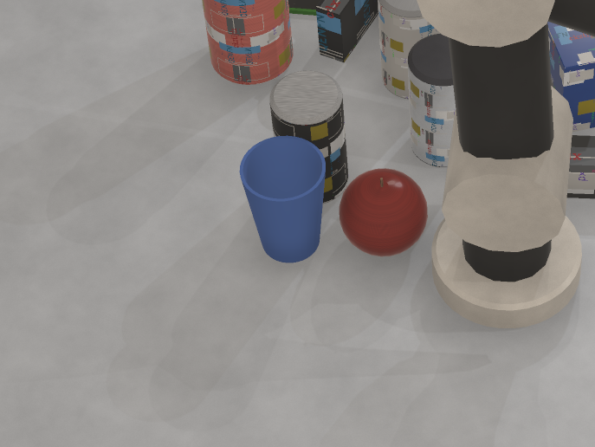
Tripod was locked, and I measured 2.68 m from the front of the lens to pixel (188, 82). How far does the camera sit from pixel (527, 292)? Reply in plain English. The camera is separated from pixel (527, 292) by 2.36 m.
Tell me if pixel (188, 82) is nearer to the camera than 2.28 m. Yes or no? no
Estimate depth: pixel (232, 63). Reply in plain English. The depth at pixel (232, 63) is 2.63 m.
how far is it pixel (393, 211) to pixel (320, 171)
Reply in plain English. The vector from pixel (393, 211) to pixel (320, 171) has a length of 0.1 m.
